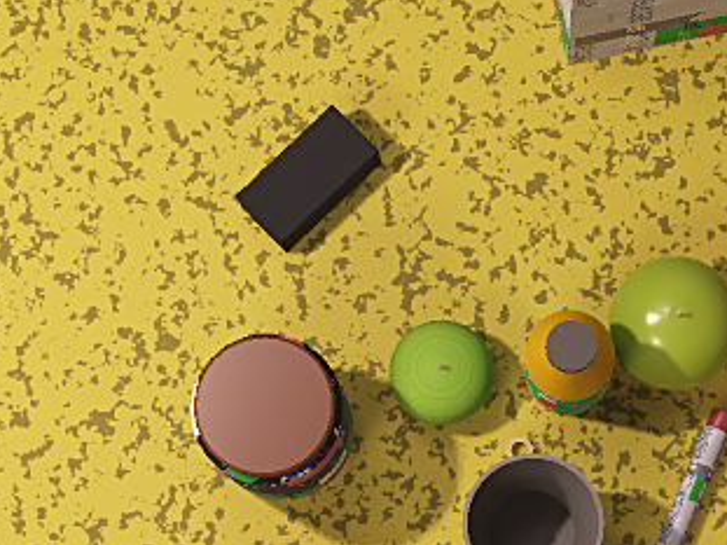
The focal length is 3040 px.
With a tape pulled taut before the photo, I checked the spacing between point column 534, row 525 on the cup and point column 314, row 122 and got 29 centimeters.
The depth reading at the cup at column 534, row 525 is 192 centimeters.
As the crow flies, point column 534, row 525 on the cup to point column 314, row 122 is 29 centimeters.
